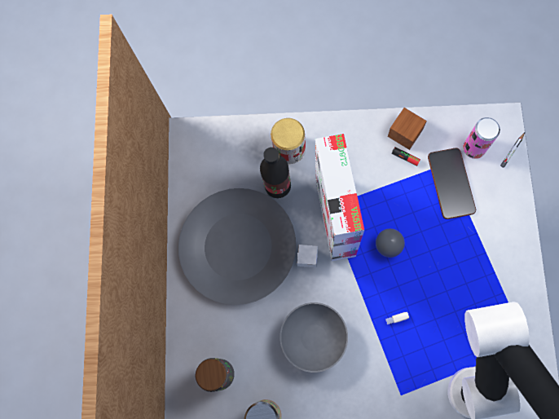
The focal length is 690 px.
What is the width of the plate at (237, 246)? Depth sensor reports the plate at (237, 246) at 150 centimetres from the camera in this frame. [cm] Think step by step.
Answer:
Depth = 150.0 cm (given)
Edge pixels: (178, 246), (295, 246)
Apparent size = 295 − 178 = 117 px
Physical size = depth × apparent size ÷ focal length = 150.0 × 117 ÷ 690 = 25.4 cm
